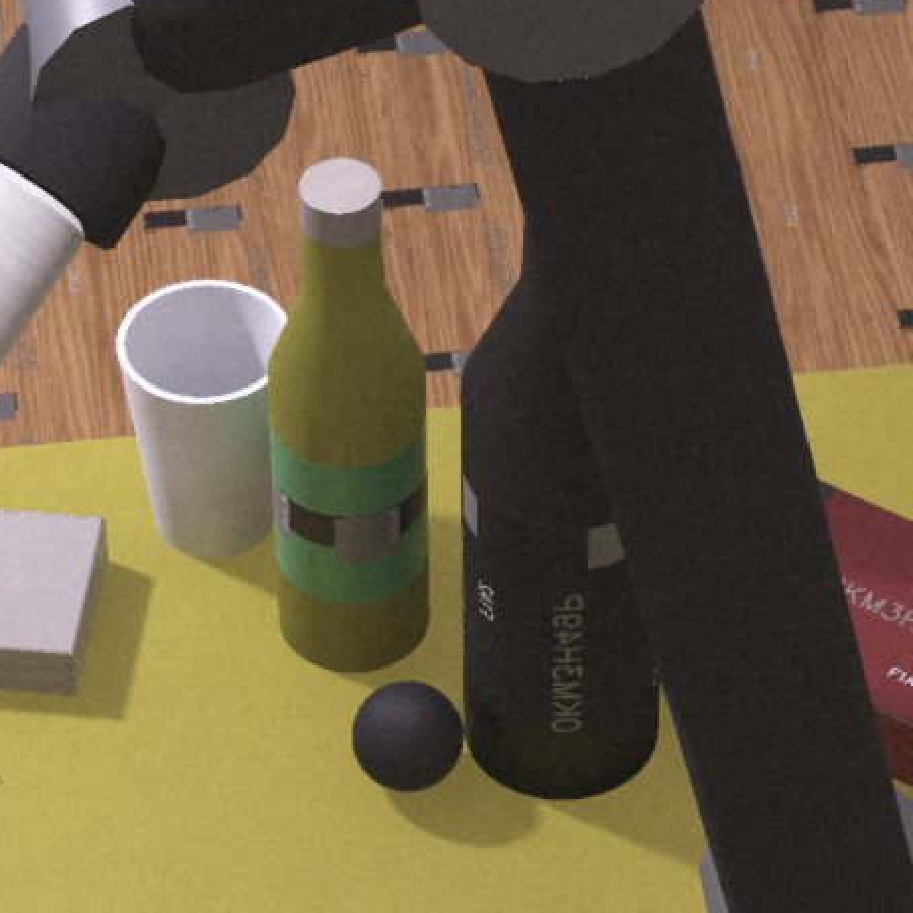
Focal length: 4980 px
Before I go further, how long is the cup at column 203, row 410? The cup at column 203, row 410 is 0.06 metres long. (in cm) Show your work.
Real size = 6.0 cm, as given
No estimate is needed, so the answer is 6.0 cm.
